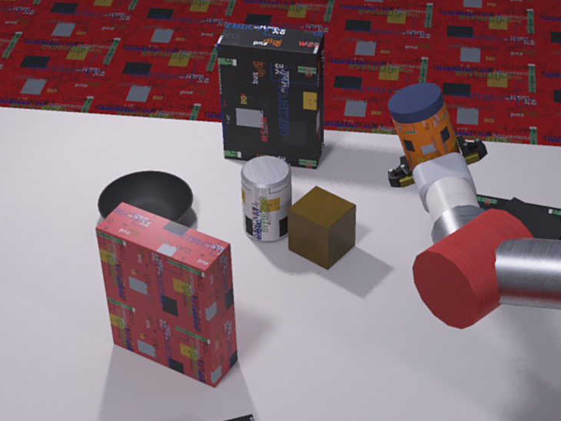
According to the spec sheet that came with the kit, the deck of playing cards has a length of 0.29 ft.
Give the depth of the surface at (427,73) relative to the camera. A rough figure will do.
11 ft.
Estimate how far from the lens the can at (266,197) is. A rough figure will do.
6 ft or so.
